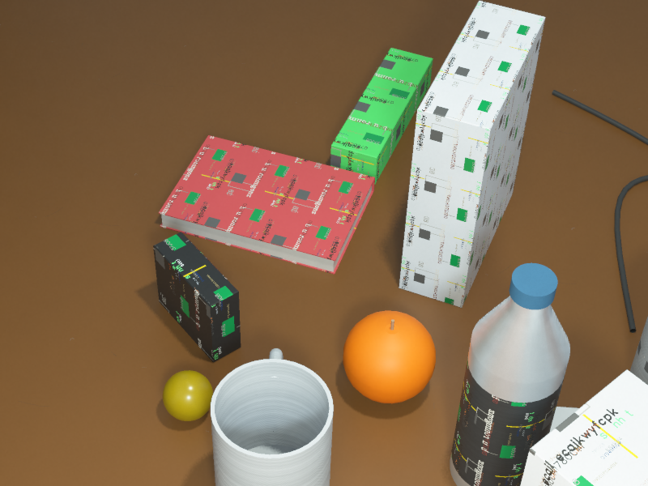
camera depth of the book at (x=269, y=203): 113.3 centimetres
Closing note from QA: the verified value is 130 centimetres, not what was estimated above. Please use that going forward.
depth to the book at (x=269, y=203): 130 centimetres
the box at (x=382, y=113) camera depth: 137.8 centimetres
